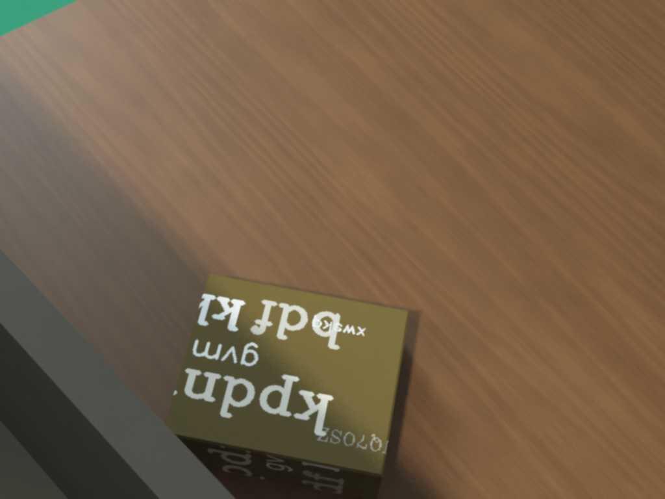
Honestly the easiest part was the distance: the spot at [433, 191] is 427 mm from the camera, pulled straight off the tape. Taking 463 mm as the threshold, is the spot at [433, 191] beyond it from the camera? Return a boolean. false
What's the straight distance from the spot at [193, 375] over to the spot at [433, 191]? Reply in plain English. Measured point to point, the spot at [193, 375] and the spot at [433, 191] are 134 mm apart.
